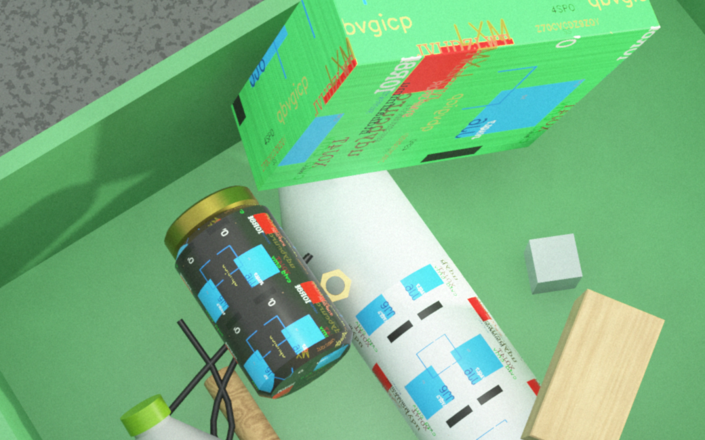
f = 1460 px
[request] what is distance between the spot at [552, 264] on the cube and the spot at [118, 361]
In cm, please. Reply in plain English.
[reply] Around 31.2 cm.
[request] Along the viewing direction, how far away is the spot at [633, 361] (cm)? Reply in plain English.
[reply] Looks like 87.5 cm.
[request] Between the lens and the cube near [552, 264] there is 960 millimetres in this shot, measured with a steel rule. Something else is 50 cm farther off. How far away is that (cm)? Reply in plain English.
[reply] Going by the figure you gave, it's 146 cm.
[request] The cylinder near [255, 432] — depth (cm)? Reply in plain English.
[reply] 93 cm from the camera.
